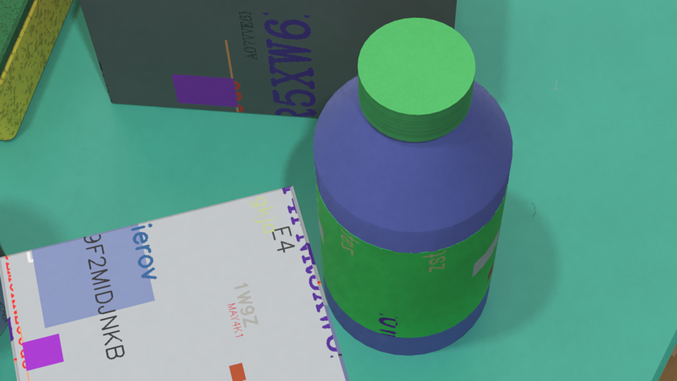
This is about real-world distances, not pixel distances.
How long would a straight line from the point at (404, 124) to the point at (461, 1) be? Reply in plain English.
The vector from the point at (404, 124) to the point at (461, 1) has a length of 18 cm.

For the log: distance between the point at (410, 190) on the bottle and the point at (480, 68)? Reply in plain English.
From the point at (410, 190) on the bottle to the point at (480, 68) it is 14.8 cm.

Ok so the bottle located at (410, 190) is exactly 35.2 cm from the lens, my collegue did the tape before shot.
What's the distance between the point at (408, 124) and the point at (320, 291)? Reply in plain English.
Measured in 3D, the distance from the point at (408, 124) to the point at (320, 291) is 8.4 cm.

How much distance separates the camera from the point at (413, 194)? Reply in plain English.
The distance from the camera to the point at (413, 194) is 35.3 cm.

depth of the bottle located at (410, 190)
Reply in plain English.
The bottle located at (410, 190) is at a depth of 35.2 cm.

